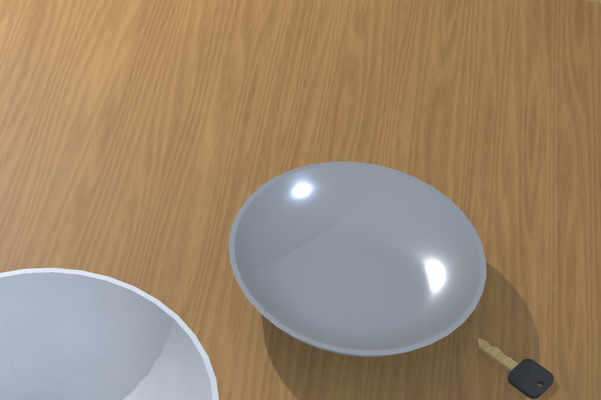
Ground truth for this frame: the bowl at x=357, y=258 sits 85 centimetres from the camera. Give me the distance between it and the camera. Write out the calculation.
Depth ≈ 85.0 cm (from the question)
So the depth is 85.0 cm.
